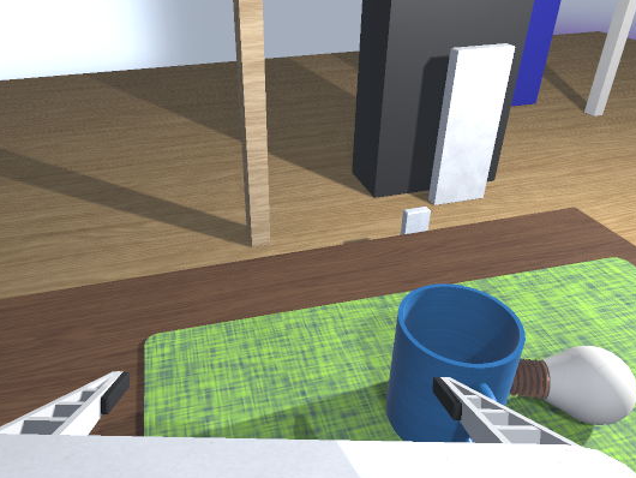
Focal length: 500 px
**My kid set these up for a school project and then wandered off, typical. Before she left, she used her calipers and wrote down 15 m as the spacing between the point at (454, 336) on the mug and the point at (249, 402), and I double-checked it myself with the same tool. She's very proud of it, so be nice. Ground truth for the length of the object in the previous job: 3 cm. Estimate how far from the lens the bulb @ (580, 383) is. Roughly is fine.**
about 34 cm

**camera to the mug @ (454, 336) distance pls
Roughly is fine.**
about 37 cm

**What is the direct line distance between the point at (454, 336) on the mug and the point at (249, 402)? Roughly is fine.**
15 m can't be right. It looks like about 15 cm.

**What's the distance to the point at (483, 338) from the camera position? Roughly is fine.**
about 36 cm

